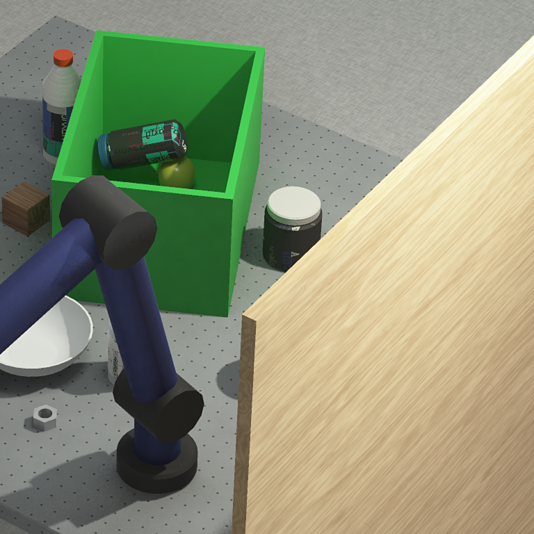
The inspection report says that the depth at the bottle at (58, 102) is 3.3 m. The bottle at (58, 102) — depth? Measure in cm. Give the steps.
Depth ≈ 330.0 cm, as given
No estimate is needed, so the answer is 330.0 cm.
